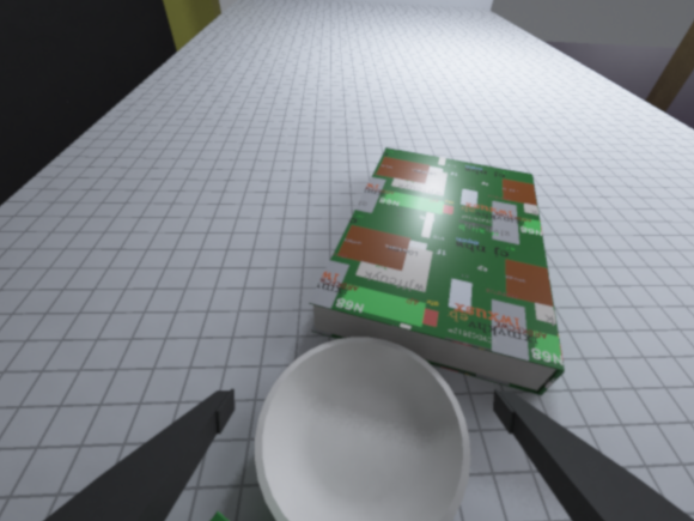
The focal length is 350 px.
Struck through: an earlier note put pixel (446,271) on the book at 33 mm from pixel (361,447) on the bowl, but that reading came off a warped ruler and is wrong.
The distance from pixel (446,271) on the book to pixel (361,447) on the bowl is 106 mm.
